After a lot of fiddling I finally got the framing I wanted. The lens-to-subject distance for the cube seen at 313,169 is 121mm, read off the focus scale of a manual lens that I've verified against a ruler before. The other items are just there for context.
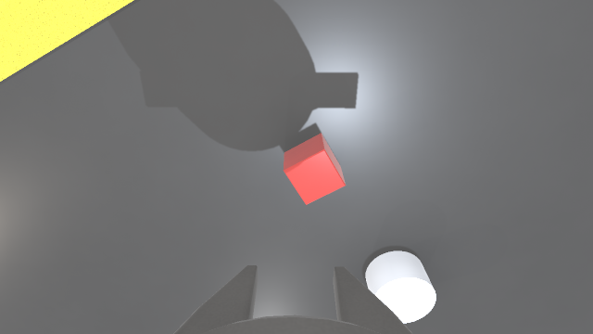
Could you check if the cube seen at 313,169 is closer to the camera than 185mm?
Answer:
yes
